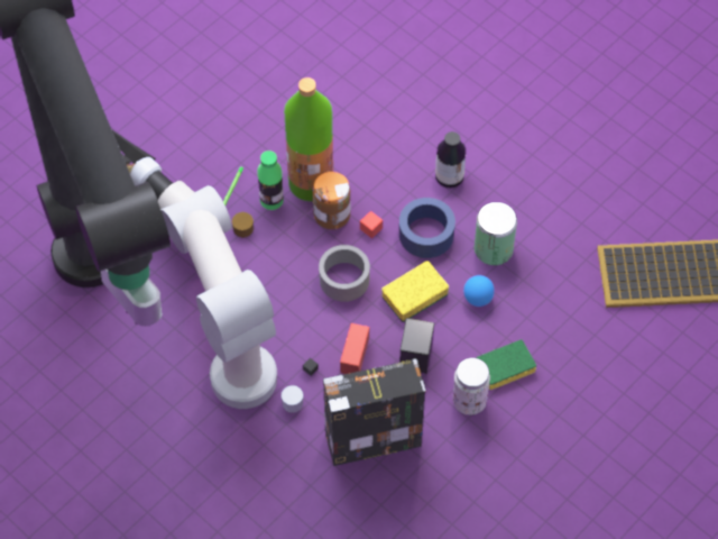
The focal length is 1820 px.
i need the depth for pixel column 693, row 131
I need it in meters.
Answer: 3.57 m
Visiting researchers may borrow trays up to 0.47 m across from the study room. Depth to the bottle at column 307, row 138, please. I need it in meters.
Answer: 3.31 m
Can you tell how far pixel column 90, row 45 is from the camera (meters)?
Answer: 3.68 m
